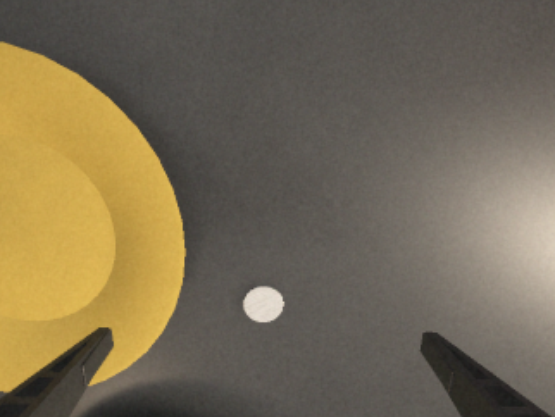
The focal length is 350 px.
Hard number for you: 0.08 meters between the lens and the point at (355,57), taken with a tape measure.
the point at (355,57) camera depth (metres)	0.08
